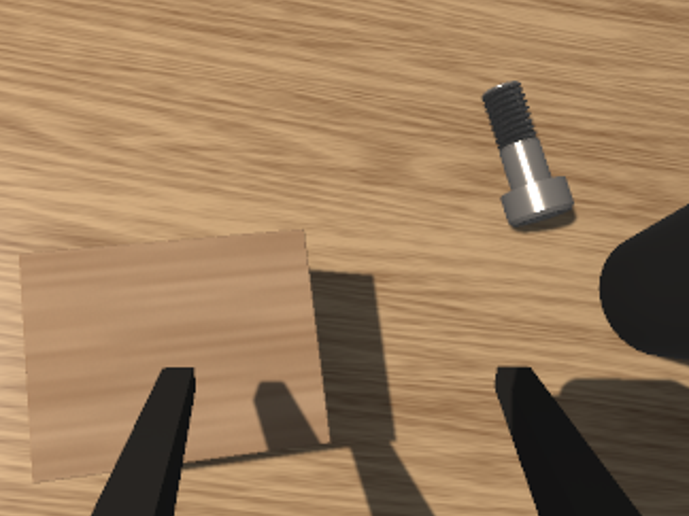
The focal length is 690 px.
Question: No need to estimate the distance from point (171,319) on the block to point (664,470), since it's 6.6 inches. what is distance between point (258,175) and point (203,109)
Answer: around 1.1 inches

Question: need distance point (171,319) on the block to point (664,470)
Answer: 6.6 inches

